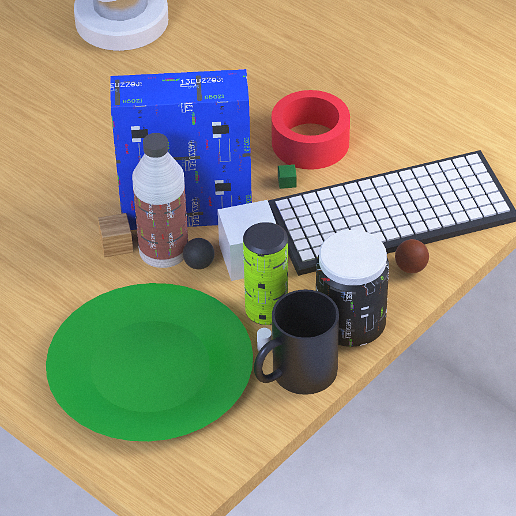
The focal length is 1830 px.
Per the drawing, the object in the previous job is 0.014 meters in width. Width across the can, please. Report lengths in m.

About 0.05 meters.

